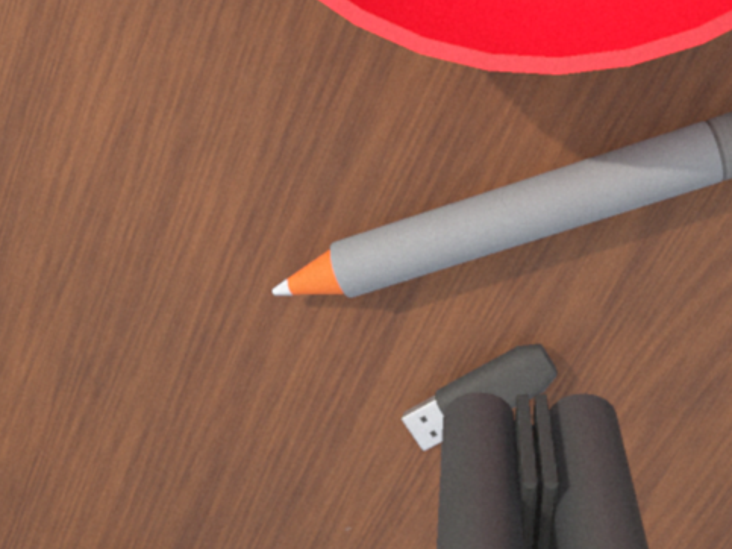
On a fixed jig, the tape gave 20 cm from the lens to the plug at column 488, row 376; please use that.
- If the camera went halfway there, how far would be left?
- That would be 10 cm.
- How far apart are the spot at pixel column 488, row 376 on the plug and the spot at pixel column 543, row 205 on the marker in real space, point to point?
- I get 5.1 cm.
